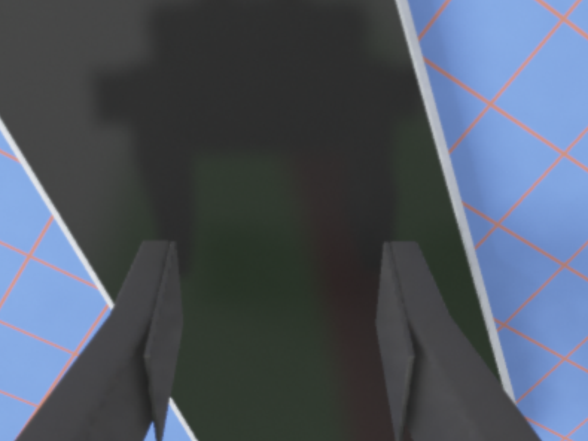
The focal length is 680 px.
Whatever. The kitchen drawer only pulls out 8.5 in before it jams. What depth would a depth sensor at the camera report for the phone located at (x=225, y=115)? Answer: Approx. 4.8 in
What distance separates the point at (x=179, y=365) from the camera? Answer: Approx. 6 in
